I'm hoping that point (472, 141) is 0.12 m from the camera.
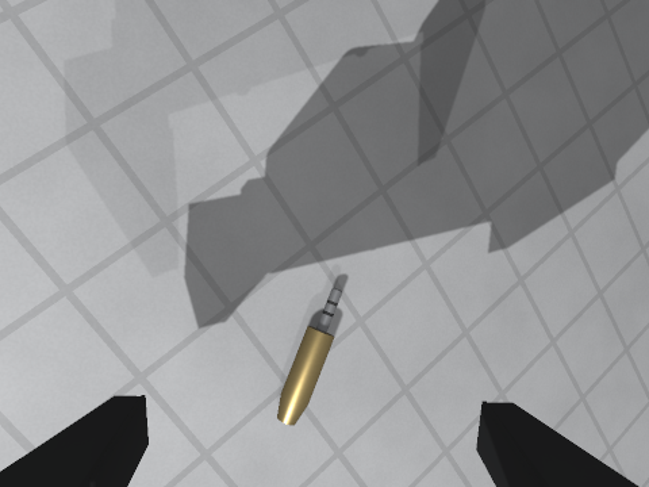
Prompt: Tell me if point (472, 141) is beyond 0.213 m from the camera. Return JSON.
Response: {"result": false}

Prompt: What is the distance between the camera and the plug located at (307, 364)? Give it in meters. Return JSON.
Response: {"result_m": 0.138}

